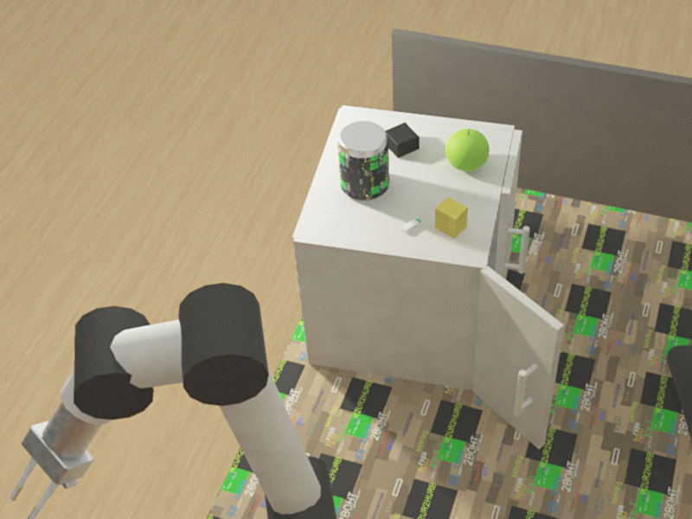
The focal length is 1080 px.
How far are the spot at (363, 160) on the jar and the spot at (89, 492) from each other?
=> approx. 1.4 meters
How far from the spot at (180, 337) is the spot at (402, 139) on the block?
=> approx. 0.7 meters
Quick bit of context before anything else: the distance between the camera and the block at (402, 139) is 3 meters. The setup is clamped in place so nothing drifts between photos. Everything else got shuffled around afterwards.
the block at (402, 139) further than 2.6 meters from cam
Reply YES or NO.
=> YES
